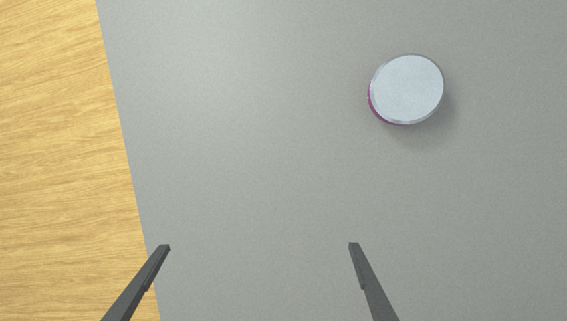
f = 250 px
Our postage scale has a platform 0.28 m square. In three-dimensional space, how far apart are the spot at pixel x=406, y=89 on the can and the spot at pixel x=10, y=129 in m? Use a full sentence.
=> Measured point to point, the spot at pixel x=406, y=89 on the can and the spot at pixel x=10, y=129 are 1.855 m apart.
